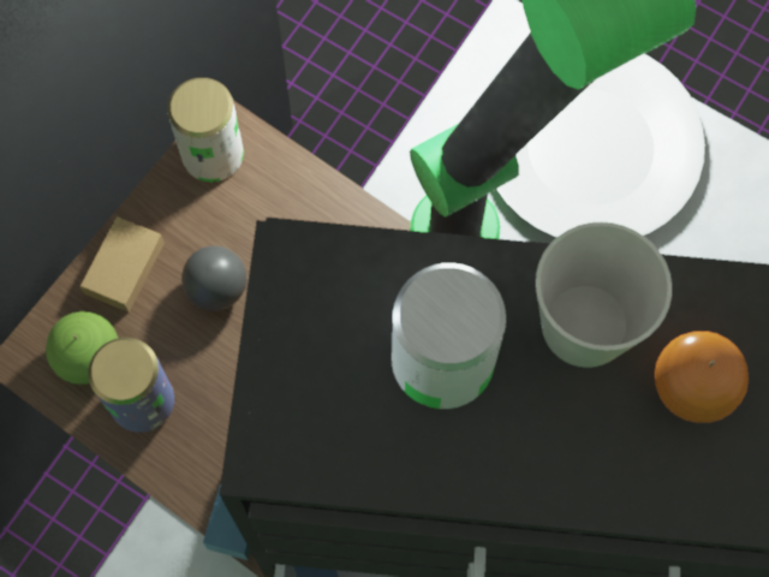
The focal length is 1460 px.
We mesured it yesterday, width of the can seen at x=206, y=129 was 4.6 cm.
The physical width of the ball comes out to 4.9 cm.
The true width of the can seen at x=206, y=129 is 4.6 cm.
